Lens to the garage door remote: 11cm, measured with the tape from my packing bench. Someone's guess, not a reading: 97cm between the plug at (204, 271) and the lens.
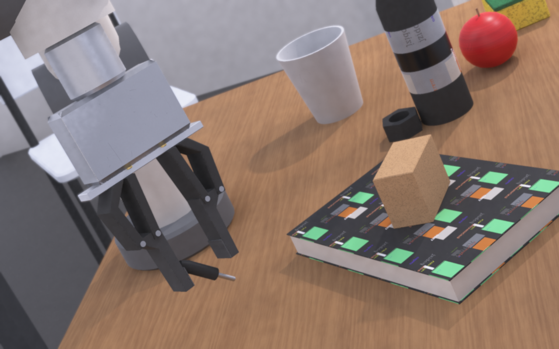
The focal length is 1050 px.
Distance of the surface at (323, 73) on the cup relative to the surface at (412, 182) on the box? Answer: 37.2cm
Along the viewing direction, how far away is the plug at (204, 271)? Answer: 82.9cm
